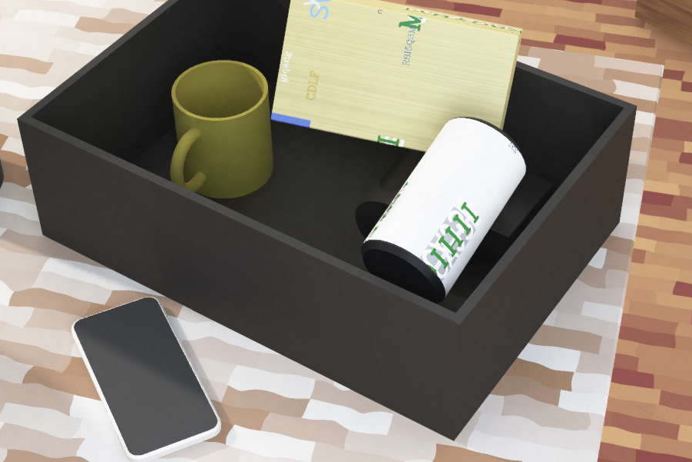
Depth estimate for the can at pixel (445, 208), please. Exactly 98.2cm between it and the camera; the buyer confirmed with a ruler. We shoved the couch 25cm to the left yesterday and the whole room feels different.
98.2cm
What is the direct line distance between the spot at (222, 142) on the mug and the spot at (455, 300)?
22.2cm
